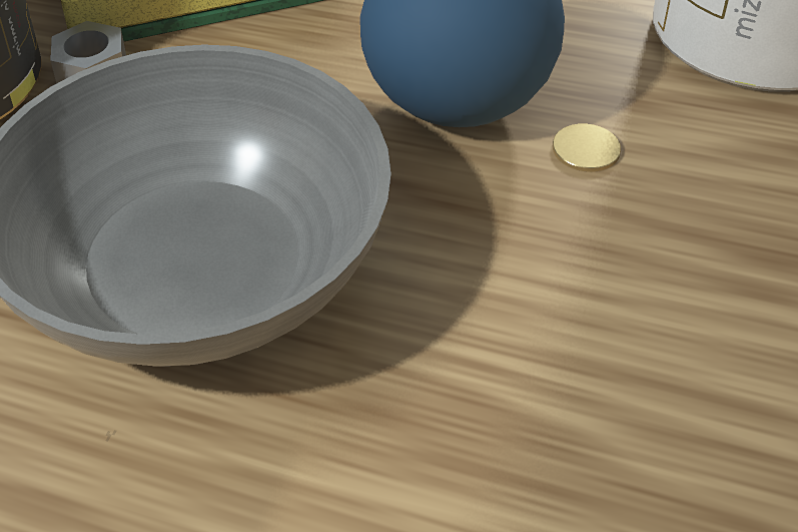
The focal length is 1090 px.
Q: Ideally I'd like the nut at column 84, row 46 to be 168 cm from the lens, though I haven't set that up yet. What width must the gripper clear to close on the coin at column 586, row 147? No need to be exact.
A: Around 2 cm
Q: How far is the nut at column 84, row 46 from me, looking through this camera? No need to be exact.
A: Around 41 cm
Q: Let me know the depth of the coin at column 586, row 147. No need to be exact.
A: Around 36 cm
